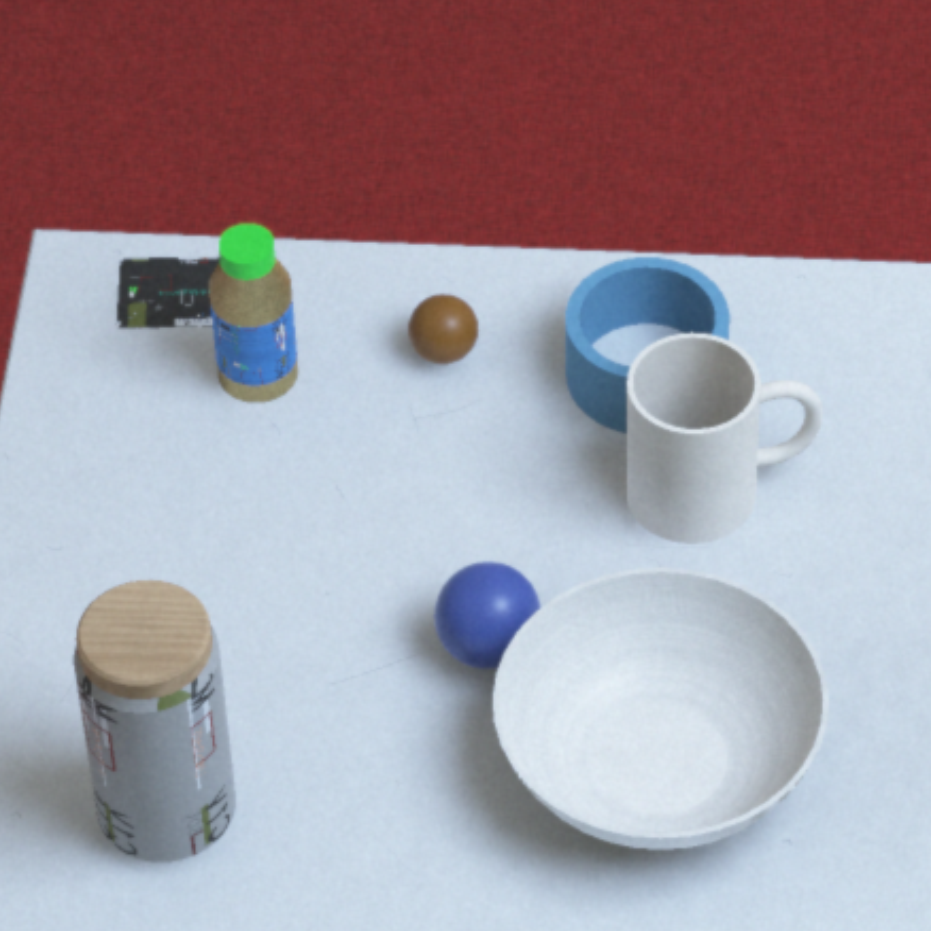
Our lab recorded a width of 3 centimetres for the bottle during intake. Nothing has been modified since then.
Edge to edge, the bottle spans 3 centimetres.
